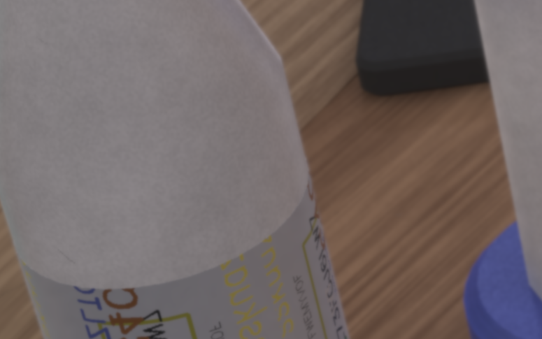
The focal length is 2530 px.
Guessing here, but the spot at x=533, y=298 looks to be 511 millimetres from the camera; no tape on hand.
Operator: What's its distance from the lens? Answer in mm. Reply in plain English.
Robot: It's about 584 millimetres away.
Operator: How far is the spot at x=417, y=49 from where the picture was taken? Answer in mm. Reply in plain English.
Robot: About 740 millimetres from the camera.
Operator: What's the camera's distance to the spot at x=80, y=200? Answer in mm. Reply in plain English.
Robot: The camera is 466 millimetres from the spot at x=80, y=200.
